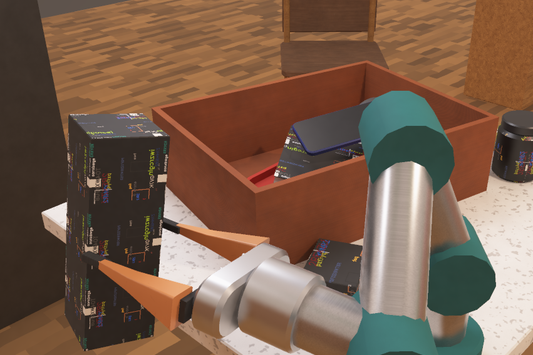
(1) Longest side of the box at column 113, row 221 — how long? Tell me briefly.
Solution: Estimated 8.5 inches.
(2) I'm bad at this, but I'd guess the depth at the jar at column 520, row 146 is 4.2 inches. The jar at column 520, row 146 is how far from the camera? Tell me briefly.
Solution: Somewhere near 38.4 inches.
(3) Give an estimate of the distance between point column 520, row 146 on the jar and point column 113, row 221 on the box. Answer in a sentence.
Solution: That's roughly 25.5 inches.
